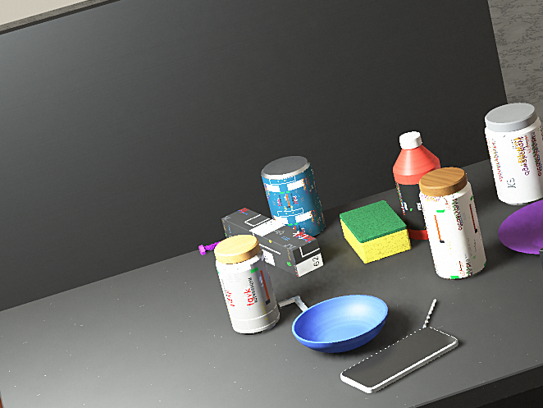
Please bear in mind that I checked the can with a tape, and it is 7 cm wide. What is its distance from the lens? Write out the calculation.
Actual size ≈ 7.0 cm (your figure)
Opposite edges: (269, 204), (318, 192)
Size in pixels = sqrt((318 - 269)^2 + (204 - 192)^2) = 50 px
Focal length ≈ 1980 px
Depth = focal length * actual size / size in pixels = 1980 * 7.0 / 50 = 277.2 cm
